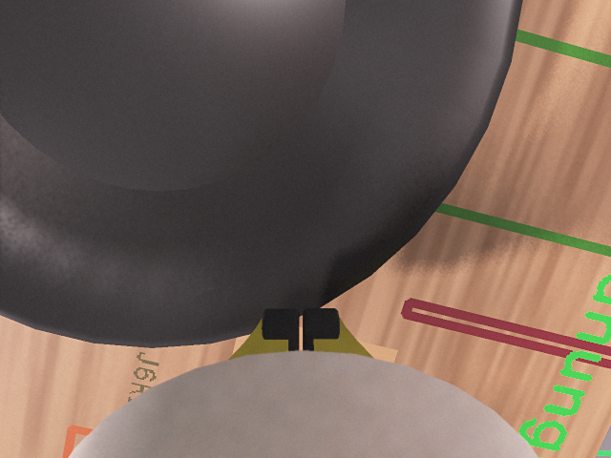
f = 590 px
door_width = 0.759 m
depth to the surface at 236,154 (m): 0.168
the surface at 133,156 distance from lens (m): 0.168
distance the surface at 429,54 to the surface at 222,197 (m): 0.068
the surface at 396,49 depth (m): 0.154
